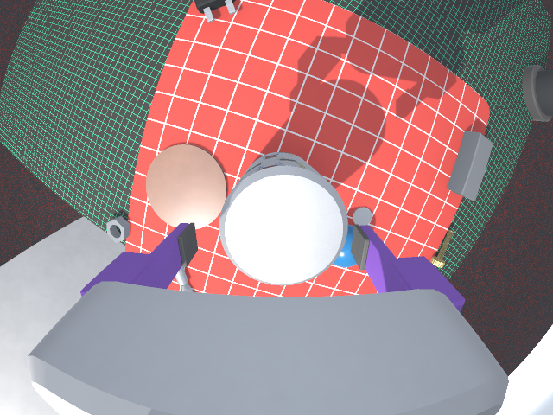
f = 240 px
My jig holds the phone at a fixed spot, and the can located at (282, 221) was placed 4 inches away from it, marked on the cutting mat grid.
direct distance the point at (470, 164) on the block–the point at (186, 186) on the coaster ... 9.2 inches
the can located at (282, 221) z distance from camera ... 4 inches
